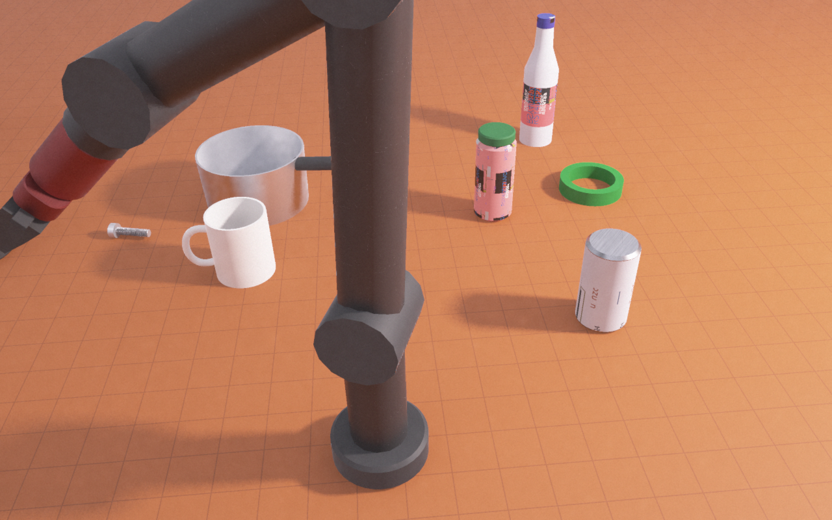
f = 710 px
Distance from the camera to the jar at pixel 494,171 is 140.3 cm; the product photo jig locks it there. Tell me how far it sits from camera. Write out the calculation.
Depth: about 140.3 cm (as stated)
So the depth is 140.3 cm.
